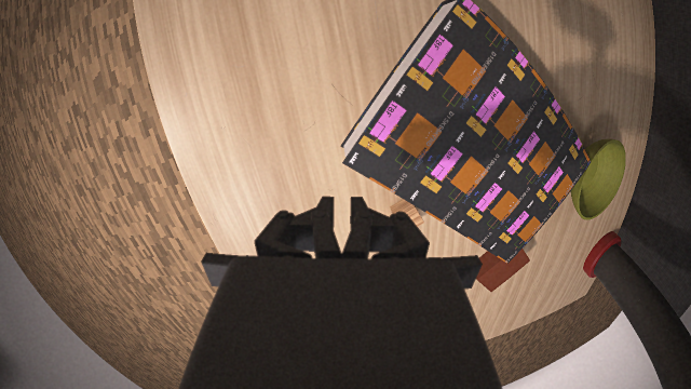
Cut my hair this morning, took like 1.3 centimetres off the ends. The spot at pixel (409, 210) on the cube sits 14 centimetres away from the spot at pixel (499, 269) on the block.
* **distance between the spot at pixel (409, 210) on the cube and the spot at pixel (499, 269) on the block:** 14 centimetres.
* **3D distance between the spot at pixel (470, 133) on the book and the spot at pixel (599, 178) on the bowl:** 23 centimetres.
